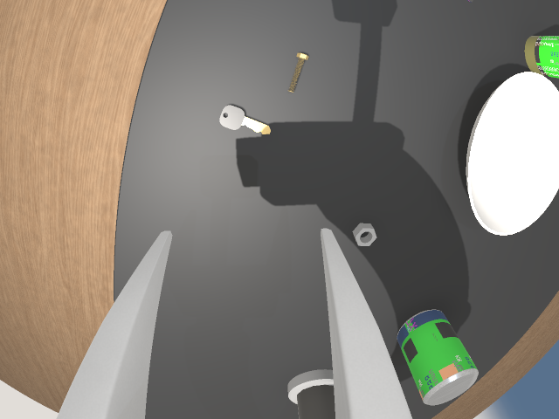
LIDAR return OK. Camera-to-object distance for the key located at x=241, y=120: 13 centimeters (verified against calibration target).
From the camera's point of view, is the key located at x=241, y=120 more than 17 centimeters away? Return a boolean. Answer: False
